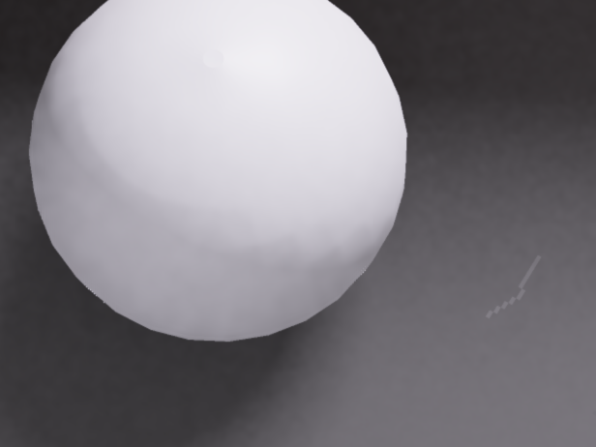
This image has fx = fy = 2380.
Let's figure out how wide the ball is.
roughly 55 millimeters
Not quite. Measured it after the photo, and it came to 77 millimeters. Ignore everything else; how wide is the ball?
77 millimeters
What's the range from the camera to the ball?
roughly 461 millimeters
